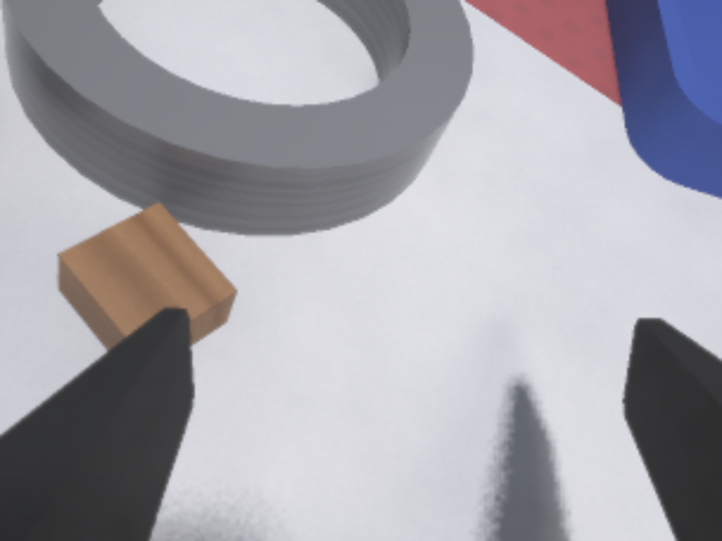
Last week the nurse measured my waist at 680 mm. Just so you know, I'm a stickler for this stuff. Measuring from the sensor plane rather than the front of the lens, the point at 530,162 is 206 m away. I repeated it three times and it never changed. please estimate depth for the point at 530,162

Roughly 206 mm. The 206 m figure must have the wrong number or unit.

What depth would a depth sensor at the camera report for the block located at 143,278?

138 mm.

